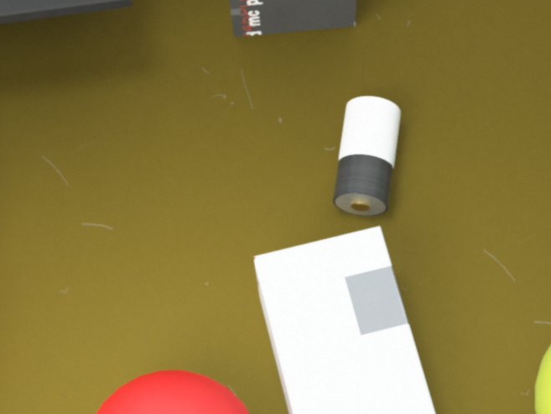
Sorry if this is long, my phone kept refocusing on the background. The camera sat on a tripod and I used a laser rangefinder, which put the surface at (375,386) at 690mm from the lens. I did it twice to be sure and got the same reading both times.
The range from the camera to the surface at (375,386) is 690mm.
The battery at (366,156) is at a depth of 772mm.
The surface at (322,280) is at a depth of 713mm.
